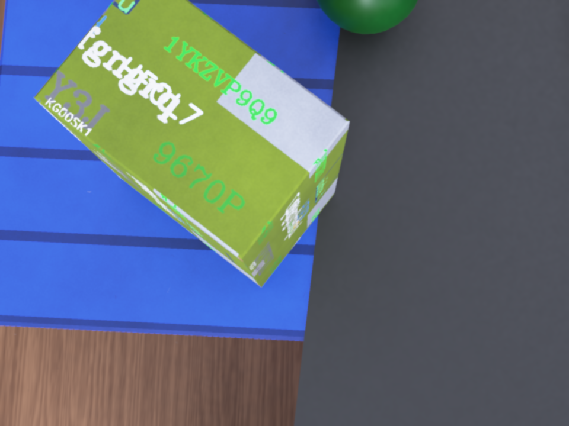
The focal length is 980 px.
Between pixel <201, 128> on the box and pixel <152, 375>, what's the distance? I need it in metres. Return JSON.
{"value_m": 1.049}
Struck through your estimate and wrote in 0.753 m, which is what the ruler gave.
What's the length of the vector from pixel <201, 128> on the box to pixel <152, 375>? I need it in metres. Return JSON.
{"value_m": 0.753}
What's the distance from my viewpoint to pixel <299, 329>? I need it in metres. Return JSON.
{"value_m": 0.365}
